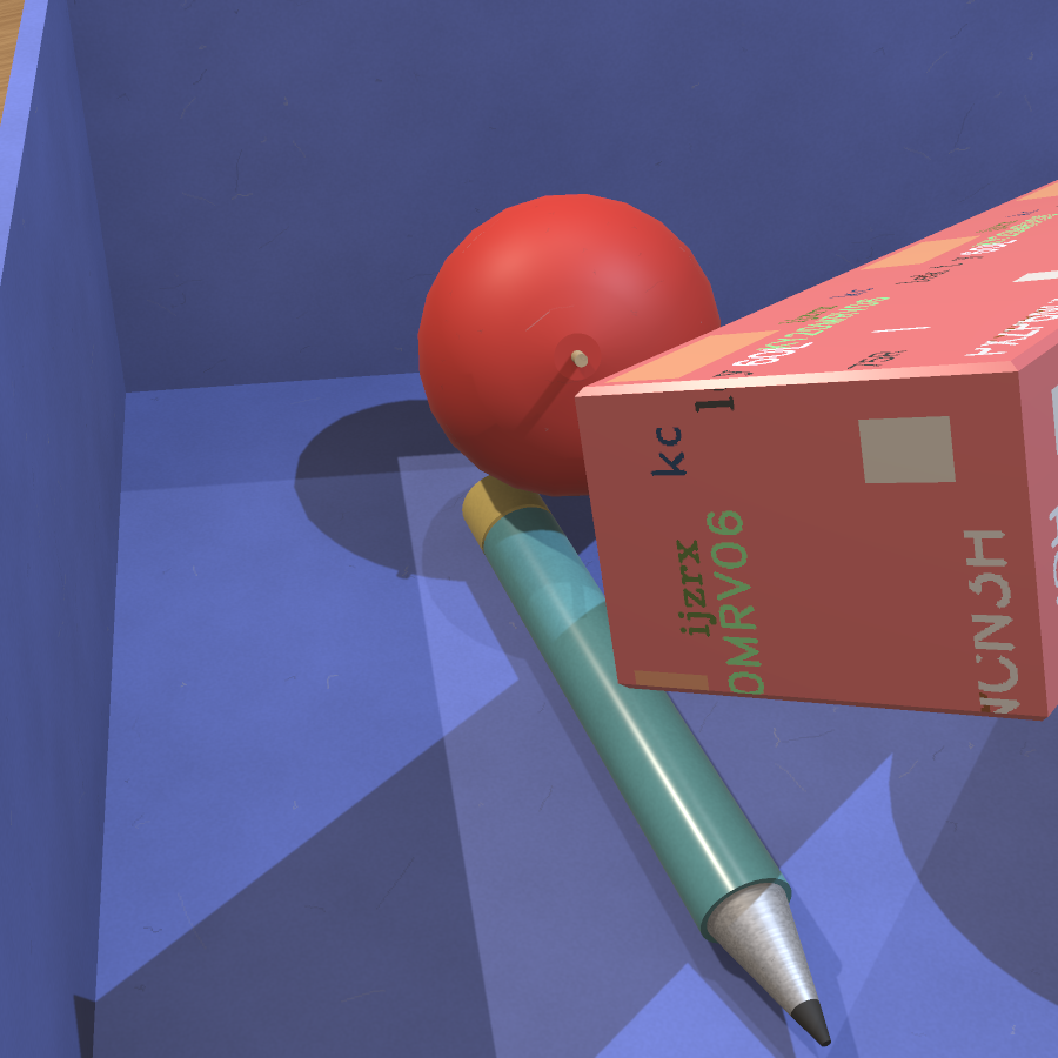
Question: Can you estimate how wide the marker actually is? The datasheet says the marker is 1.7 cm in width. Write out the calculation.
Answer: Physical span = 1.7 cm (as stated)
No estimate is needed, so the answer is 1.7 cm.
